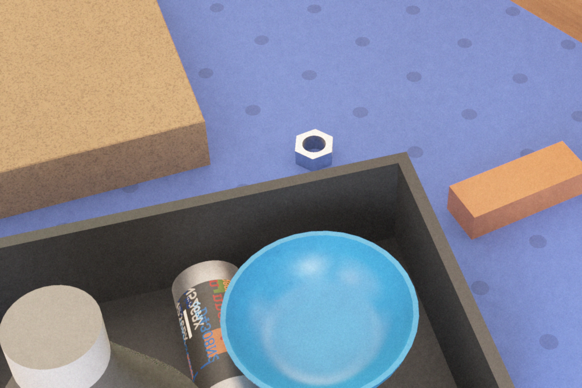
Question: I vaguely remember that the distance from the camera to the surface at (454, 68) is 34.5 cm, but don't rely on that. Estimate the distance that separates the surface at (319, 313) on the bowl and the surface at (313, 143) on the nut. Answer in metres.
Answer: 0.178

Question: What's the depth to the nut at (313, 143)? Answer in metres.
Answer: 0.8

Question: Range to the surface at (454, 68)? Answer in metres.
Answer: 0.857

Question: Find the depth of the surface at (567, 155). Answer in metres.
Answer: 0.761

